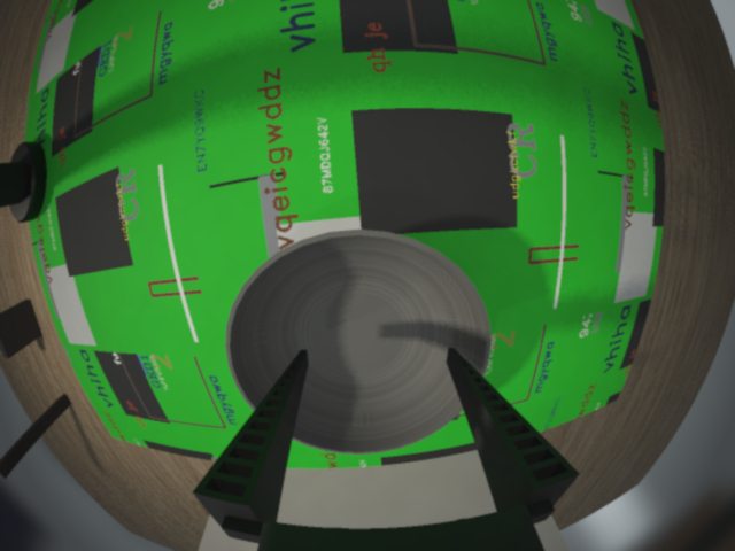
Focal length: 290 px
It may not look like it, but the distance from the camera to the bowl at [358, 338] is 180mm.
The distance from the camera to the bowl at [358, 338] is 180mm.
